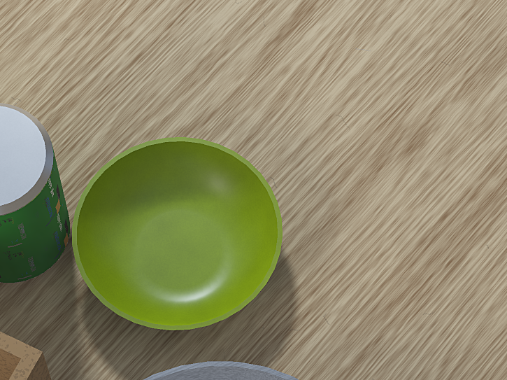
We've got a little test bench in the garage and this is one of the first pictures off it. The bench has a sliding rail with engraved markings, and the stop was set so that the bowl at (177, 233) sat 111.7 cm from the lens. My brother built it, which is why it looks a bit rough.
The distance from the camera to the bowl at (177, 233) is 111.7 cm.
